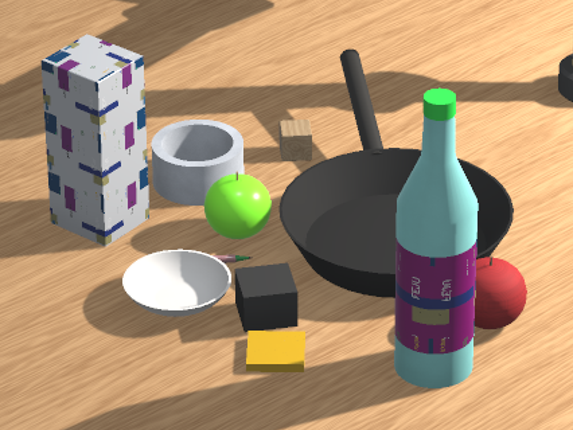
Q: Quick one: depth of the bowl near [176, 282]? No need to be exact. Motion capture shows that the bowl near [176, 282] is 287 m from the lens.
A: About 287 cm, going by the photo. Is 287 m a typo?
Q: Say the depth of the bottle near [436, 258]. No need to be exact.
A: about 264 cm
